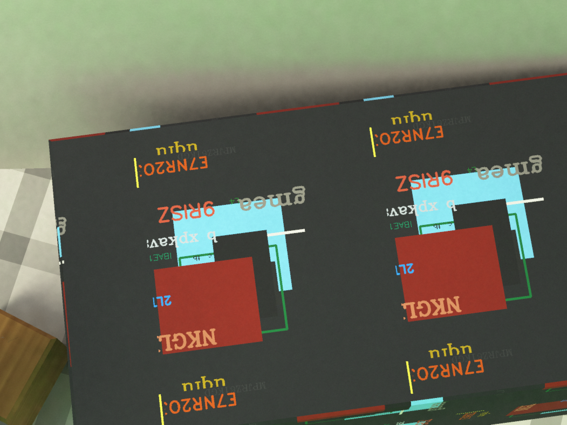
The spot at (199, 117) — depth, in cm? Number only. 32.6
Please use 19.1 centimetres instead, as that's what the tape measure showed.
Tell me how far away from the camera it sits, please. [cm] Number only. 19.1
